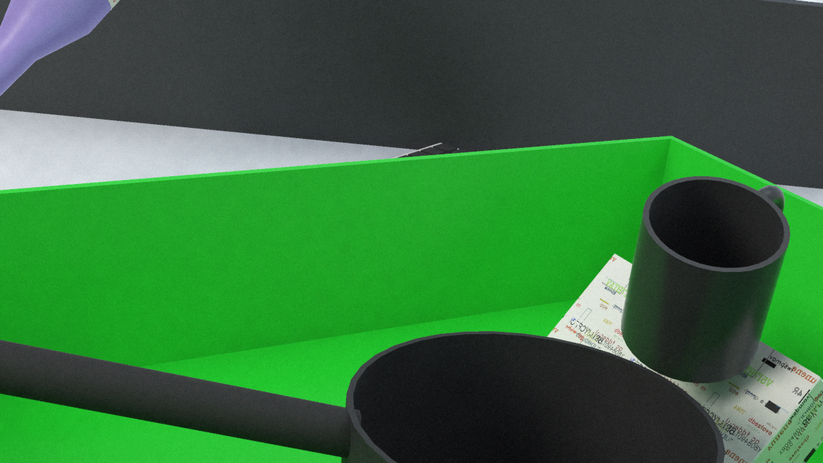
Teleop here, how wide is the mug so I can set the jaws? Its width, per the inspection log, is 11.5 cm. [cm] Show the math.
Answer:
True size = 11.5 cm (from the question)
Answer: 11.5 cm
